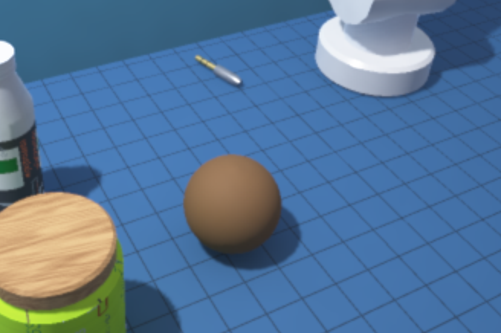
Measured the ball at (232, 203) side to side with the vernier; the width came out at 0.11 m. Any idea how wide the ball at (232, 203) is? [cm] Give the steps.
Physical size ≈ 11.0 cm (given)
There's nothing to calculate: the width is 11.0 cm.
